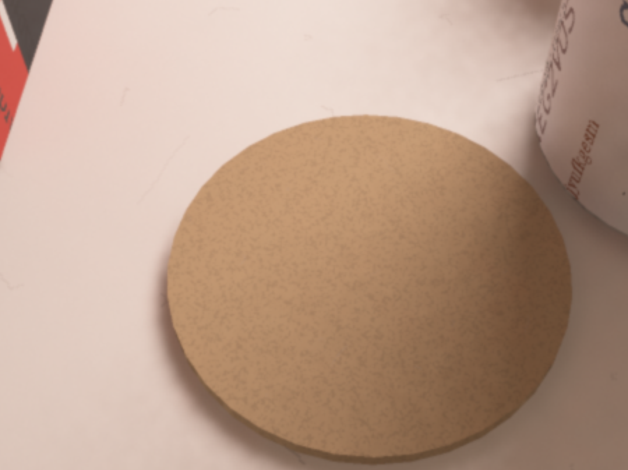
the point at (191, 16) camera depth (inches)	10
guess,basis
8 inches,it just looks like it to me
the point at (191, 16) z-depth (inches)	10
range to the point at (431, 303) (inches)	8
